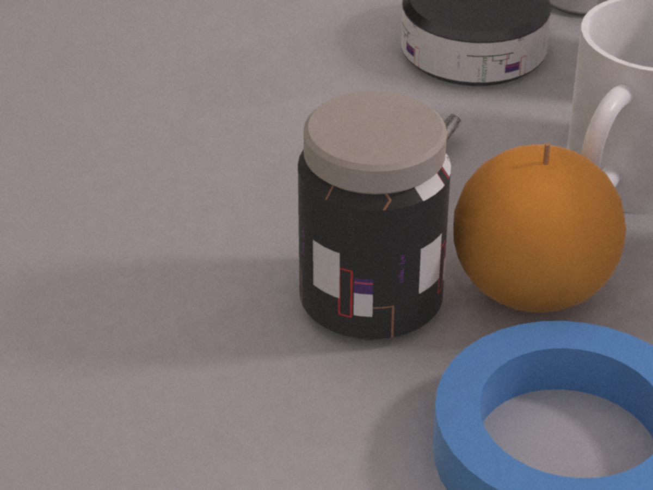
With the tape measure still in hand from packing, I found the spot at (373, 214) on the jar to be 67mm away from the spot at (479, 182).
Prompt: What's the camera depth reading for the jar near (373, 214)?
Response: About 653mm.

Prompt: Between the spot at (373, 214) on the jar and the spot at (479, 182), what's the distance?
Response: 67mm.

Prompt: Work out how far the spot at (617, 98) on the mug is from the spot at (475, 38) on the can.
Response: About 144mm.

